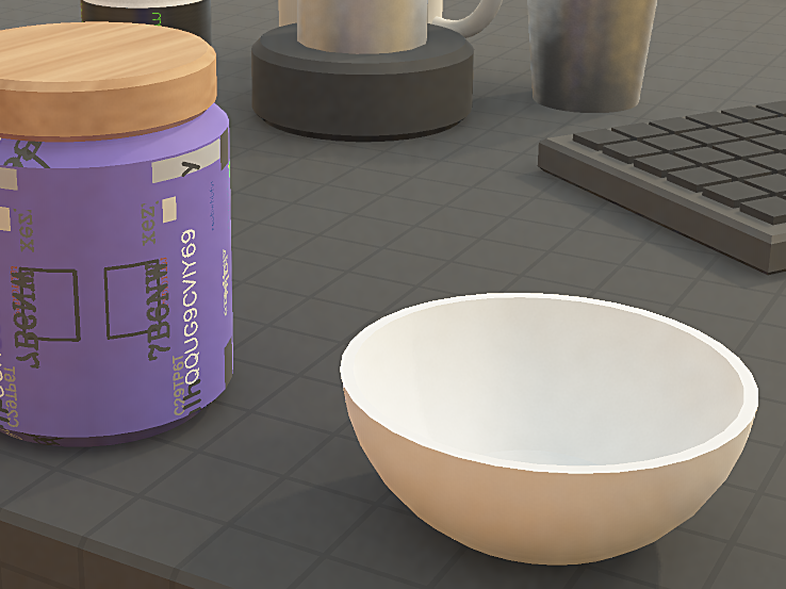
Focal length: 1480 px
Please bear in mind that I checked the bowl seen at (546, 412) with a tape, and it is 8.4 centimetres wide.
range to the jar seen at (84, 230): 36 centimetres
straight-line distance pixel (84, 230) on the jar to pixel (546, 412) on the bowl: 12.6 centimetres
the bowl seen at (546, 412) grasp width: 8.4 centimetres
